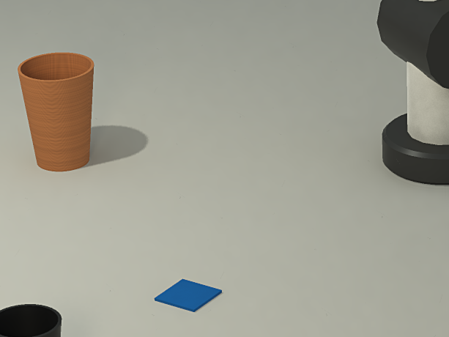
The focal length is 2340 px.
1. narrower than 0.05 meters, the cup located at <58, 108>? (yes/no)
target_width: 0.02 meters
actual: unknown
No
